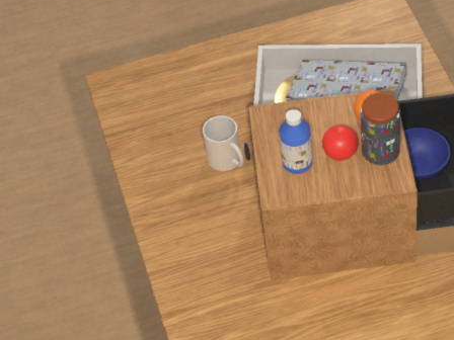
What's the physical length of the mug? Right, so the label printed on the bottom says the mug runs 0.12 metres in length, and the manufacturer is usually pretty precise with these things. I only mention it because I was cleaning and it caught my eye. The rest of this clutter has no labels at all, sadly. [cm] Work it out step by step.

Physical size = 12.0 cm (from the question)
Answer: 12.0 cm
